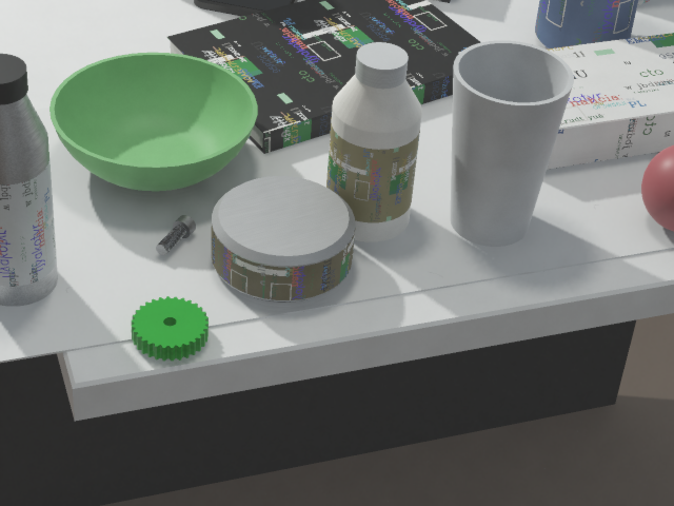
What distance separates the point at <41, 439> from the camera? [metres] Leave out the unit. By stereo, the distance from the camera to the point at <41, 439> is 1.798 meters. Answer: 1.798
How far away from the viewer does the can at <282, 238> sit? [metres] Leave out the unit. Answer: 0.863
